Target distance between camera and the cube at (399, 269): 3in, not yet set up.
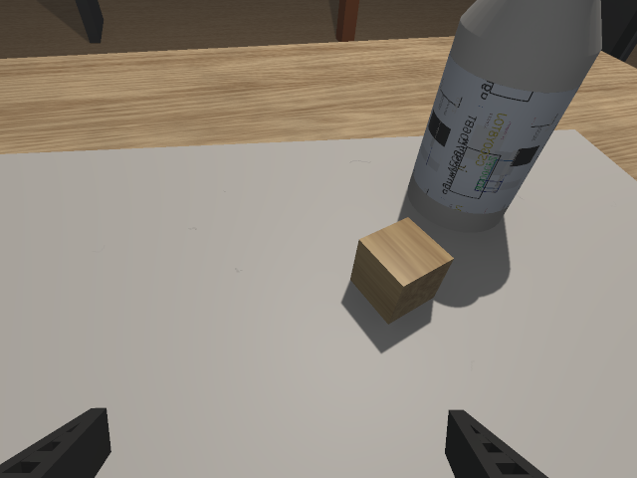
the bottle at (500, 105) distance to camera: 6in
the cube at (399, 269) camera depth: 6in
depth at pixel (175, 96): 12in
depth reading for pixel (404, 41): 17in
